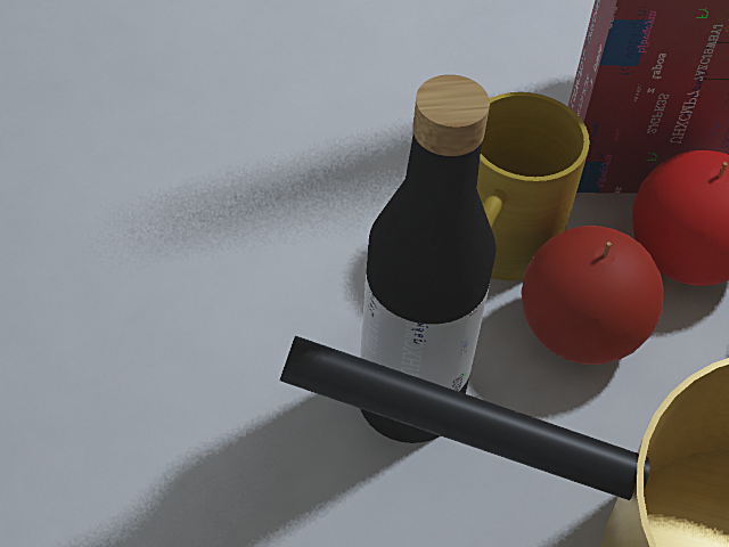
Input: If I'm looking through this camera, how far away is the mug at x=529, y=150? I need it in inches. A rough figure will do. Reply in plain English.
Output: 28 inches or so.
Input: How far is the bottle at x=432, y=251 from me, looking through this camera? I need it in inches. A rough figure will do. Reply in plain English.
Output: Its depth is about 20 inches.
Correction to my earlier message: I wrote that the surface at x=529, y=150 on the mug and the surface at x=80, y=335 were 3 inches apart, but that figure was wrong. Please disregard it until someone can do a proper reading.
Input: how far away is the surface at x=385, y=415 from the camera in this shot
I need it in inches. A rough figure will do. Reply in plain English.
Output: Somewhere near 20 inches.
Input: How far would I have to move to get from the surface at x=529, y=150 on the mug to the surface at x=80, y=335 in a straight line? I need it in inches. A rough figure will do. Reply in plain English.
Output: ~11 inches
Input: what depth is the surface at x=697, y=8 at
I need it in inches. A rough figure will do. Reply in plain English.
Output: Roughly 25 inches from the viewpoint.
